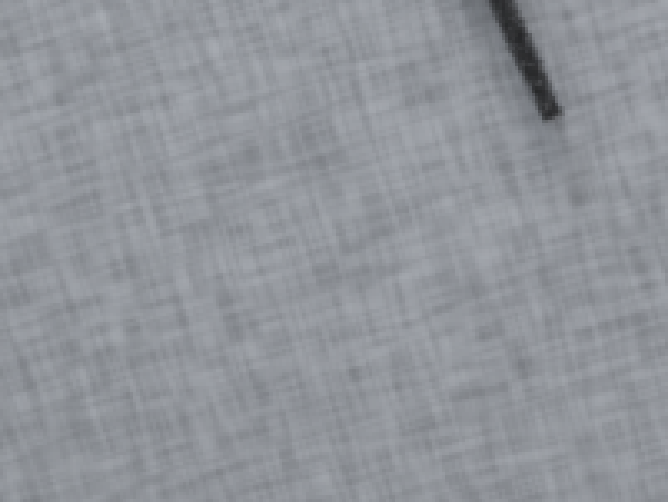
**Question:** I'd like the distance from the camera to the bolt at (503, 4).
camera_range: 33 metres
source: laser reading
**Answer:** About 0.274 metres, going by the photo. Is 33 metres a typo?

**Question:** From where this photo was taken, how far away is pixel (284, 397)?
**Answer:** About 0.3 metres.

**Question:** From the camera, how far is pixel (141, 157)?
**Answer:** About 0.302 metres.

